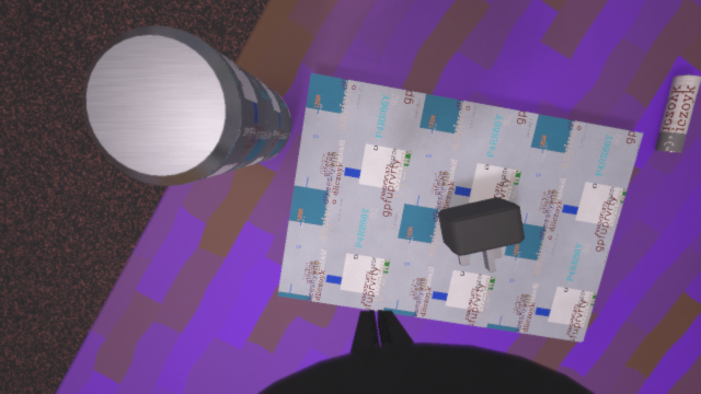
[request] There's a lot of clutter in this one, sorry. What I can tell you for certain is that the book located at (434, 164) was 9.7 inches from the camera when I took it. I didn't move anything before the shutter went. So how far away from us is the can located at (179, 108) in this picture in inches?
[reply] 4.8 inches.
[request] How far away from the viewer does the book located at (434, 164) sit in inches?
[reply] 9.7 inches.
